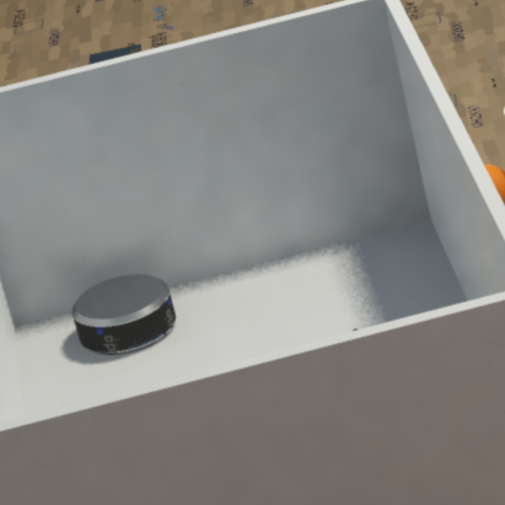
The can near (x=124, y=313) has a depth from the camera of 2.43 meters.
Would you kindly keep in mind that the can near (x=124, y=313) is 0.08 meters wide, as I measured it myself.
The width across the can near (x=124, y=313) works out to 0.08 meters.
